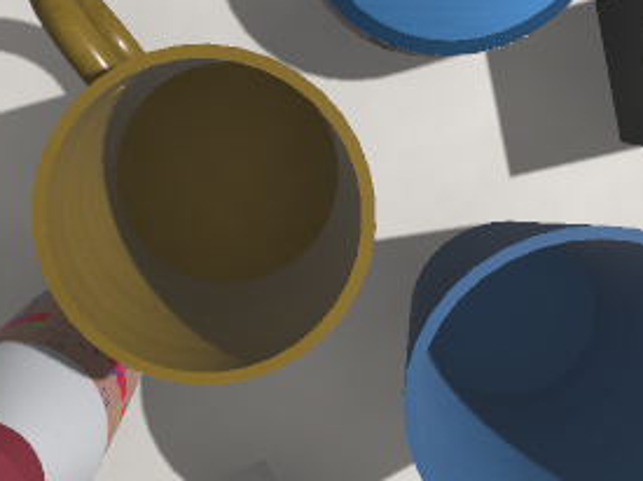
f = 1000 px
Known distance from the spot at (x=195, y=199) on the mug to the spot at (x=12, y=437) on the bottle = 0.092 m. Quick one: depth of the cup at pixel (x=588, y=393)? Around 0.239 m.
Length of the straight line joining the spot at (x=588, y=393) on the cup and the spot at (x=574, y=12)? Around 0.087 m.
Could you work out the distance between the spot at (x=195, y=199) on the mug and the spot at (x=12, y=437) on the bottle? 0.092 m.
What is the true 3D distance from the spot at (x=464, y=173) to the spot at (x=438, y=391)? Around 0.052 m.
